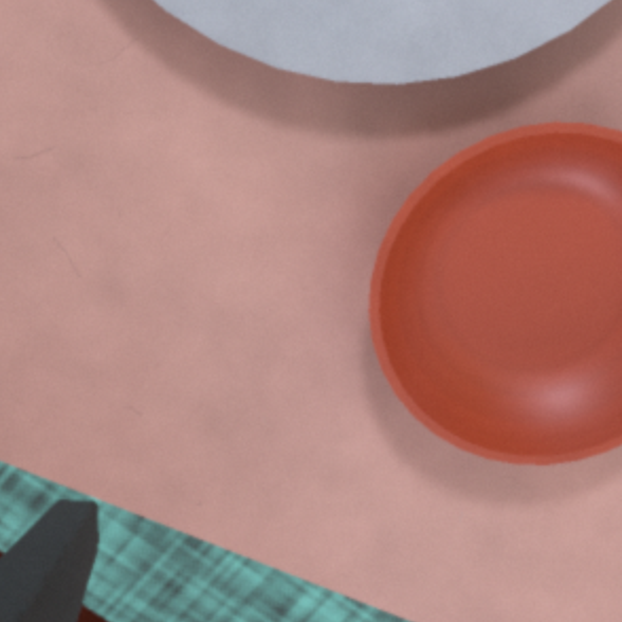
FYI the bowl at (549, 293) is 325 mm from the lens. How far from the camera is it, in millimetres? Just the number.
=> 325
